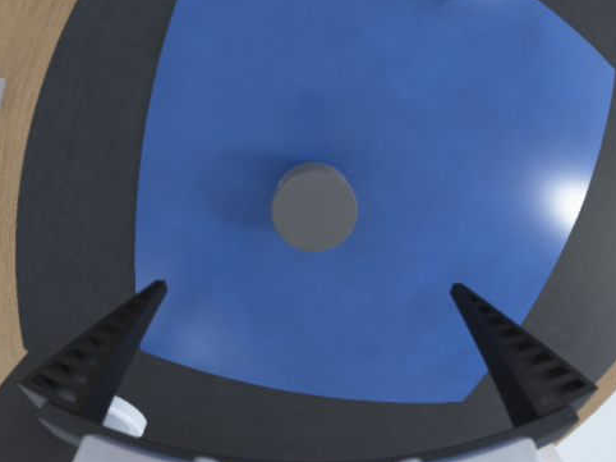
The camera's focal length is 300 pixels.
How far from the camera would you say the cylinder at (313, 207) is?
18.3 cm
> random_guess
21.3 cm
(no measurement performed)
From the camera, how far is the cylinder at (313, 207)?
18.3 cm
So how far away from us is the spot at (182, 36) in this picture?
16.3 cm
